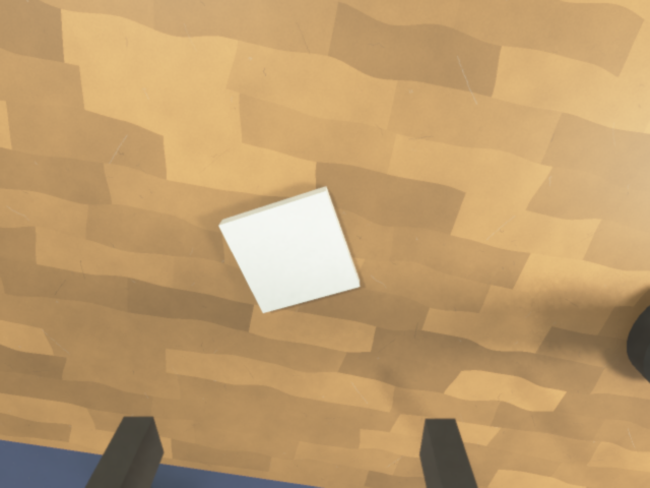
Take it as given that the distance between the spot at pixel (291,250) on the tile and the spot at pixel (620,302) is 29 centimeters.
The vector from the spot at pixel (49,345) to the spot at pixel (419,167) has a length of 38.2 centimeters.
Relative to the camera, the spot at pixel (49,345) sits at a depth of 38 centimeters.
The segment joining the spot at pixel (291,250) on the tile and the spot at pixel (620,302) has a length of 29 centimeters.
